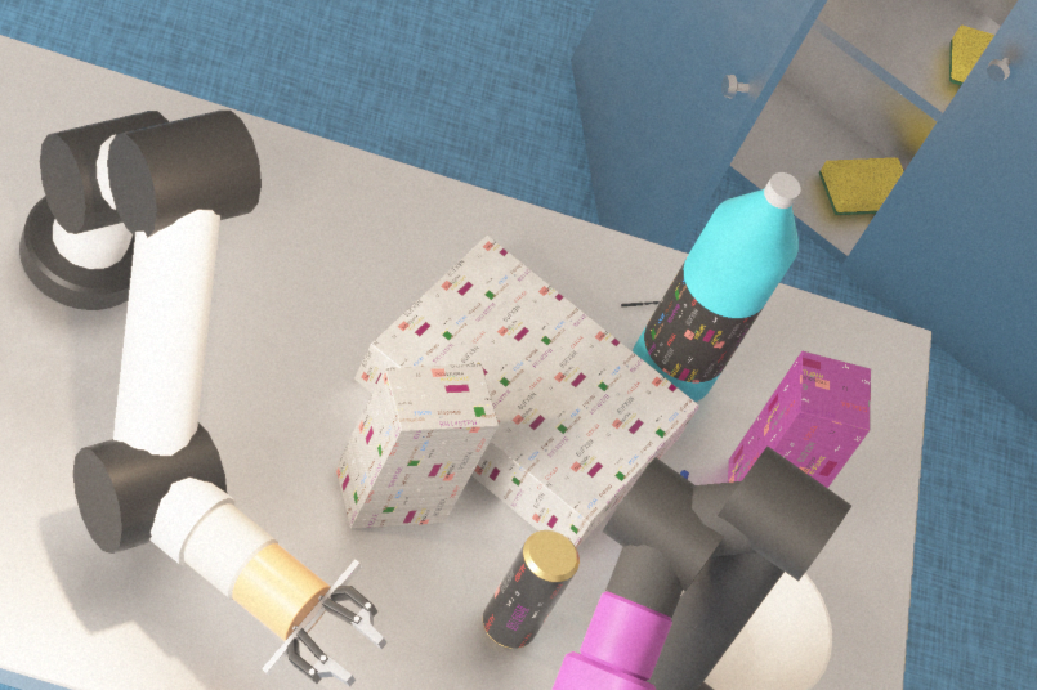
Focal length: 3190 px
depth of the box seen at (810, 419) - 2.96 meters
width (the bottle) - 0.09 meters
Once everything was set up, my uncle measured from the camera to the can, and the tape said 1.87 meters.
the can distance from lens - 1.87 meters
